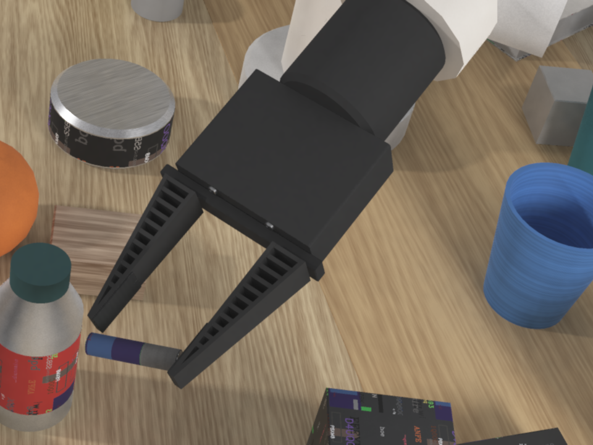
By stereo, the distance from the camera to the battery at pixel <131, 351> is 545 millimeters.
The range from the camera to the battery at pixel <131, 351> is 545 millimeters.
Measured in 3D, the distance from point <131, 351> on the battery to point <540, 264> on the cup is 298 millimeters.
